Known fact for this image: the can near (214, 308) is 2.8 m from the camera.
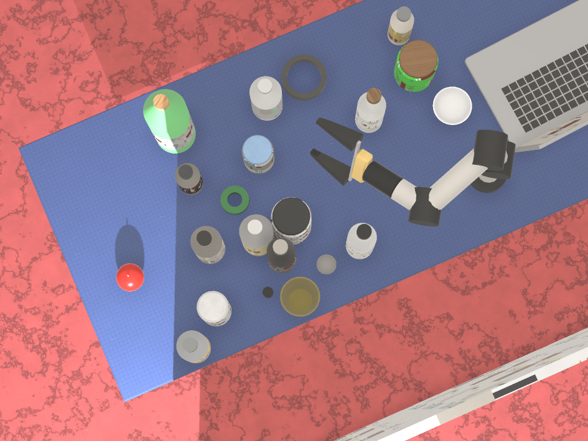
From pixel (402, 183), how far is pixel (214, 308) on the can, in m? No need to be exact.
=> 0.5 m.
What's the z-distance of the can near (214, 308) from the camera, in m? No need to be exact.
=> 2.8 m.
